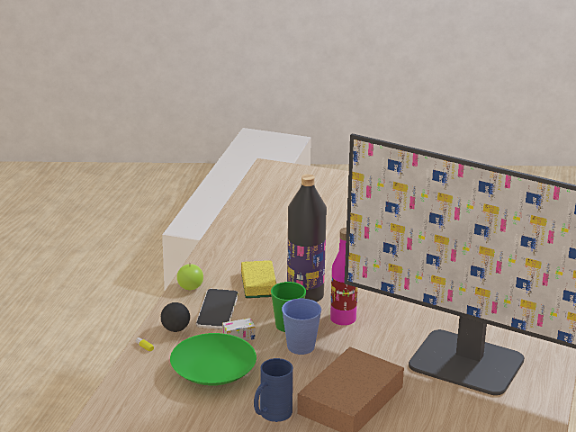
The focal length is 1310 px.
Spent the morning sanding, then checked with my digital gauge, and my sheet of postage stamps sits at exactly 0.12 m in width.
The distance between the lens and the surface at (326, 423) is 2.66 m.
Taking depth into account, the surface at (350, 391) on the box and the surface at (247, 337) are 0.34 m apart.
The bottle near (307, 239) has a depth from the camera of 2.98 m.
